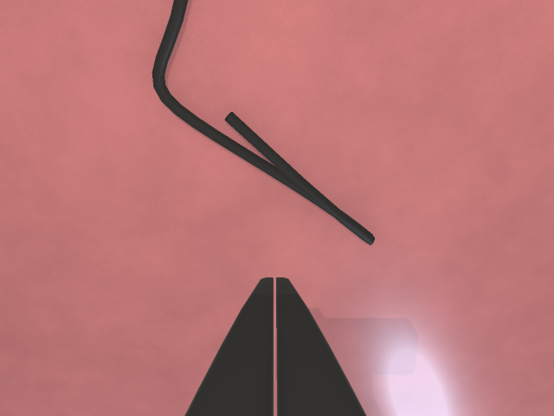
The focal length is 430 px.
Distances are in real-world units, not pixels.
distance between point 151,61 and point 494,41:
18.1cm.
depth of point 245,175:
26.7cm.
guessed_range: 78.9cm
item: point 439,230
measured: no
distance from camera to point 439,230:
29.4cm.
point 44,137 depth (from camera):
25cm.
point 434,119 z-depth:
25cm.
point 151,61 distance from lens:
22.8cm.
